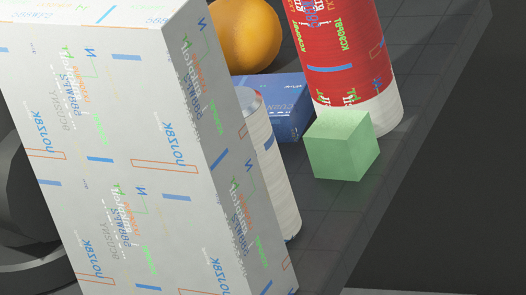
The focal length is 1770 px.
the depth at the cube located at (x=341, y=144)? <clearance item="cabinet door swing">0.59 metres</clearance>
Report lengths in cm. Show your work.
Actual span ≈ 6.7 cm
Edge pixels: (304, 142), (378, 147)
Apparent span = √((378 − 304)² + (147 − 142)²) = 74 px
Depth = focal length × actual span / apparent span = 1770 × 6.7 / 74 = 160.3 cm
